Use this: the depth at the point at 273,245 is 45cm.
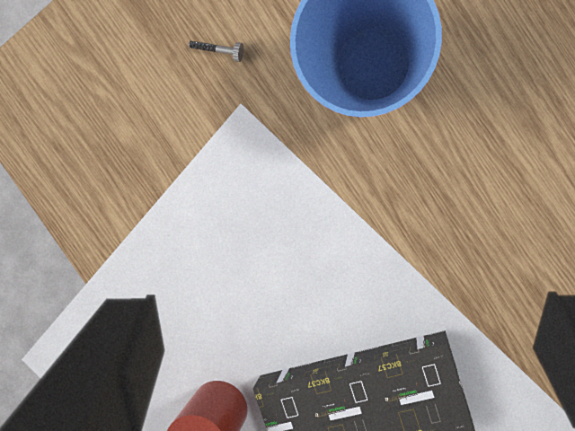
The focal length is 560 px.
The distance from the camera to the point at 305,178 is 43.7cm.
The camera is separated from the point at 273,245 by 45cm.
